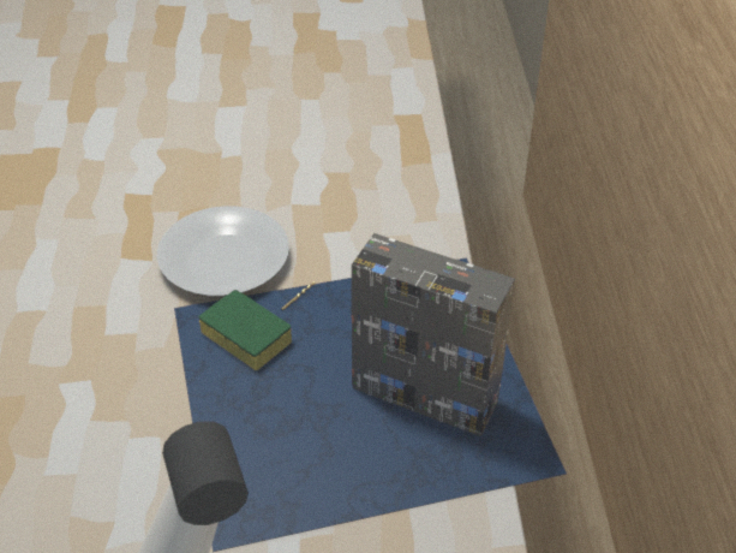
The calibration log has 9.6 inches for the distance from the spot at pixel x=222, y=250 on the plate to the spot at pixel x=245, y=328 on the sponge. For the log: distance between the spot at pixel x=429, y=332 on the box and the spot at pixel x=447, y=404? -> It comes to 6 inches.
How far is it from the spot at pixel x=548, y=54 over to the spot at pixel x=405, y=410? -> I get 75.2 inches.
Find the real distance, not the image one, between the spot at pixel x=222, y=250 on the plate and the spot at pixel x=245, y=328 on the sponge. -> The stated value is 9.6 inches.
